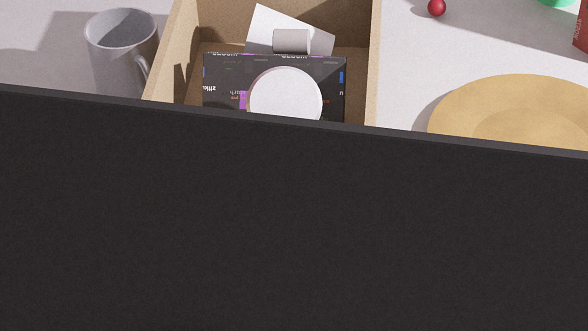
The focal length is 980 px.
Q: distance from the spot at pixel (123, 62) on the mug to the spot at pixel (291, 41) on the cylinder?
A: Approximately 20.8 centimeters.
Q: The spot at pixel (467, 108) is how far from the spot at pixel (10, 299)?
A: I get 73.2 centimeters.
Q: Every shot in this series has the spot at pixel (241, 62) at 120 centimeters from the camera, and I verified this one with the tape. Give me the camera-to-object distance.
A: That's 120 centimeters.
